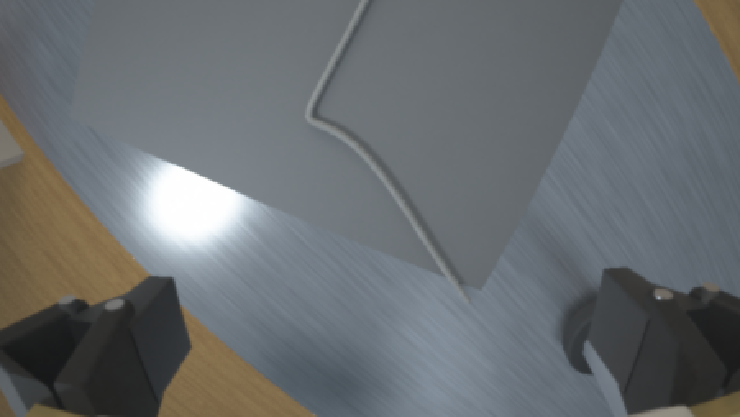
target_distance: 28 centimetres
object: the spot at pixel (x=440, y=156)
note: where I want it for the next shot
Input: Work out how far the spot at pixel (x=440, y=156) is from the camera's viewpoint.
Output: 36 centimetres
